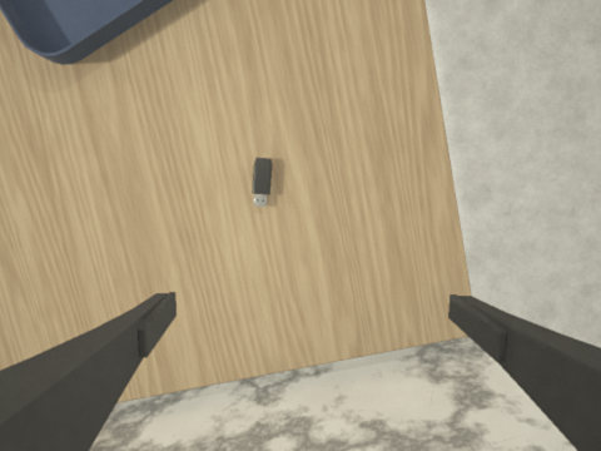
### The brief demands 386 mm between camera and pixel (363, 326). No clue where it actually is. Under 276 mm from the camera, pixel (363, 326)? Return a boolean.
False

